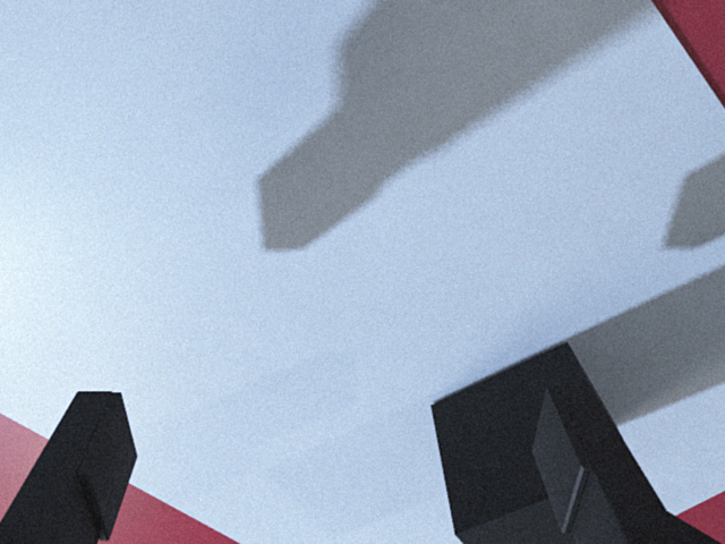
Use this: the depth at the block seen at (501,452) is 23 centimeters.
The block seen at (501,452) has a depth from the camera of 23 centimeters.
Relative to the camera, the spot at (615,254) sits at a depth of 23.2 centimeters.
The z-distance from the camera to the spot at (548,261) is 23.3 centimeters.
